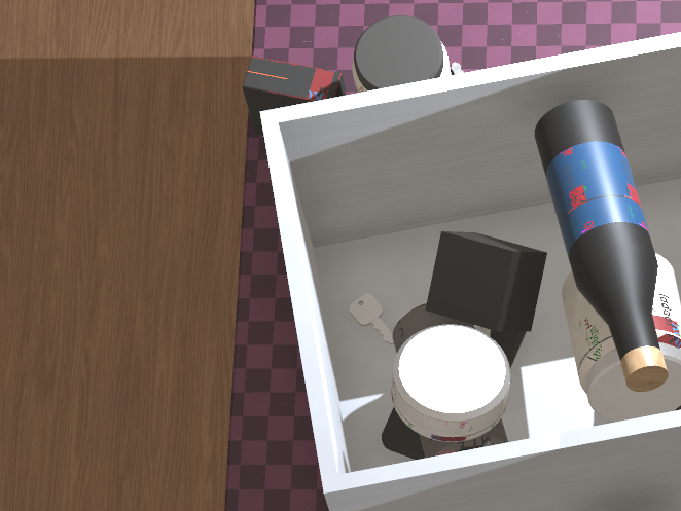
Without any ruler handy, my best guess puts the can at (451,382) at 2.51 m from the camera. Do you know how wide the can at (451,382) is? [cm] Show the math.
Depth ≈ 256.9 cm
Edges: (392, 378), (509, 387)
Span in pixels = √((509 - 392)² + (387 - 378)²) = 117 px
Focal length ≈ 3580 px
True span = depth × span in pixels / focal length = 256.9 × 117 / 3580 = 8.4 cm
